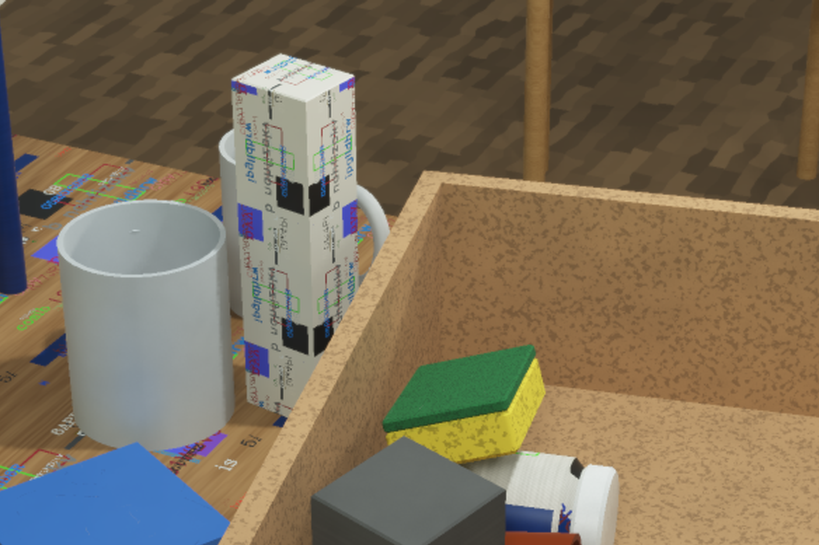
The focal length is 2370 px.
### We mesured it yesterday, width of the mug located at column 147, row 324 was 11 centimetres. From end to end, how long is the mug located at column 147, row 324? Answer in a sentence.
The overall length of the mug located at column 147, row 324 works out to 17.6 centimetres.

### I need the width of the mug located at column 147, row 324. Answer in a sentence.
The width across the mug located at column 147, row 324 works out to 11 centimetres.

